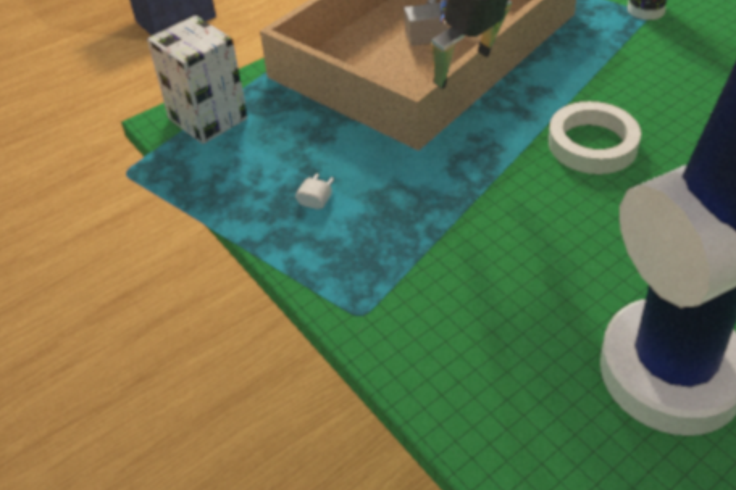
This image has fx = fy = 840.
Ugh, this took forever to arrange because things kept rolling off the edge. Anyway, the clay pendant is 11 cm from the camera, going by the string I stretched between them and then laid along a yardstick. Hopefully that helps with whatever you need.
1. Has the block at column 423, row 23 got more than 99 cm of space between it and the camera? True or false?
True.
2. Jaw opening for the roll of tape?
Around 10 cm across.
